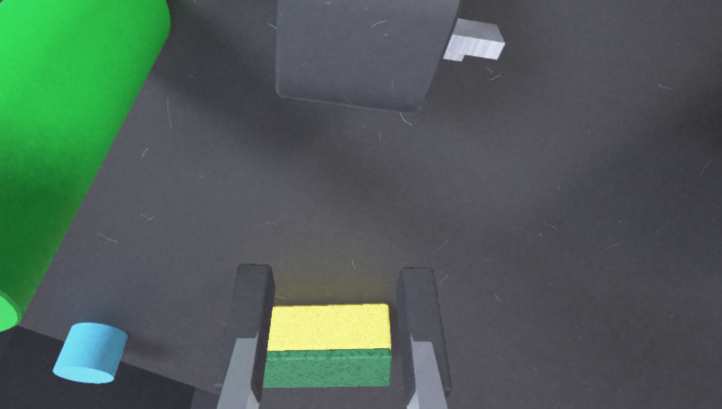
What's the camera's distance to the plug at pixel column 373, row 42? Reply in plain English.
Around 8.1 cm.
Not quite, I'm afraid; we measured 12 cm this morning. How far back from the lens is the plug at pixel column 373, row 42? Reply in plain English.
Depth: 12 cm.
